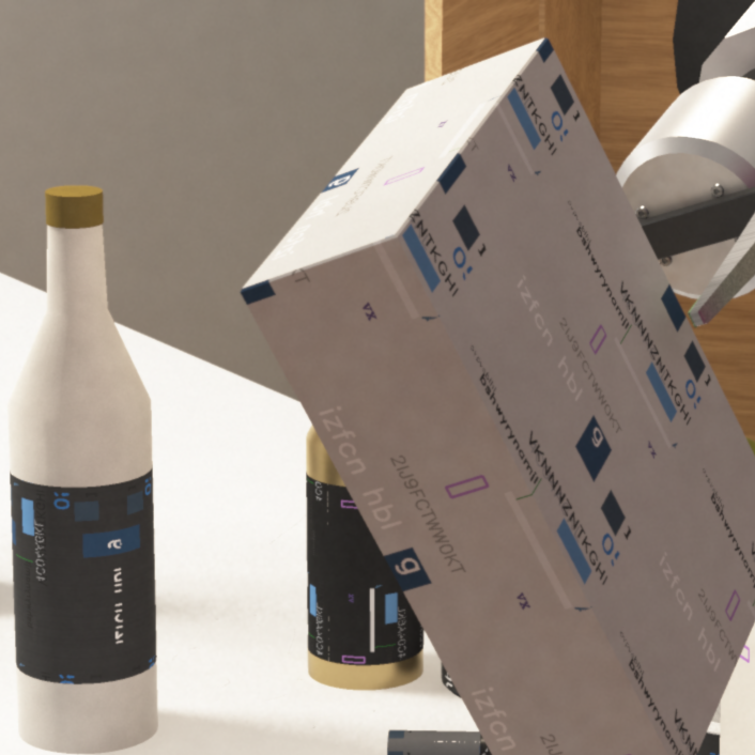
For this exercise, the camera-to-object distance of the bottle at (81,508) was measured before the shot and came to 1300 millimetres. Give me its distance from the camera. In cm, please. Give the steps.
Depth ~ 130.0 cm (given)
There's nothing to calculate: the depth is 130.0 cm.
